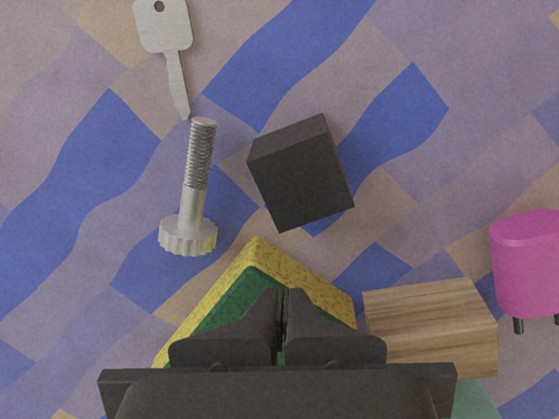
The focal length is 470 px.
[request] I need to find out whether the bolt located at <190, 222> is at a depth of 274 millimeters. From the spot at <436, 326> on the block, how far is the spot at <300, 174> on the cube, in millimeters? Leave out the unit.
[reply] 88
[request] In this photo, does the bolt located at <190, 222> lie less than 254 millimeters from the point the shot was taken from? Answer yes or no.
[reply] yes
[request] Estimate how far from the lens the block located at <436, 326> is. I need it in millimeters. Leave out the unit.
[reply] 195
